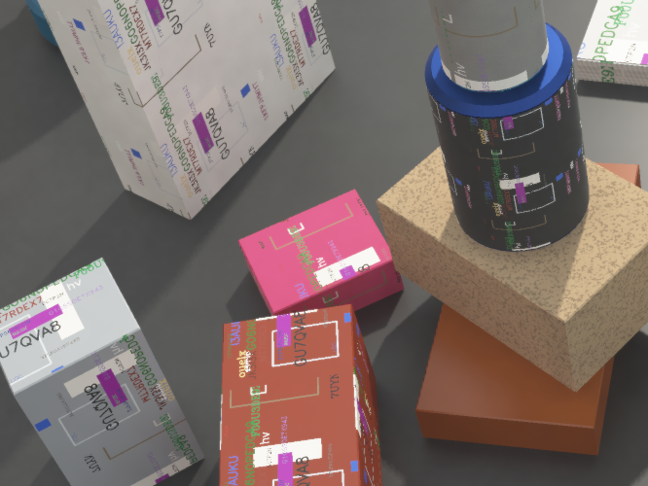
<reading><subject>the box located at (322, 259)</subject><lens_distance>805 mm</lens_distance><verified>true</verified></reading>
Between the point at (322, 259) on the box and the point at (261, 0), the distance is 161 mm.
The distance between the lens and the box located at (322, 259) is 805 mm.
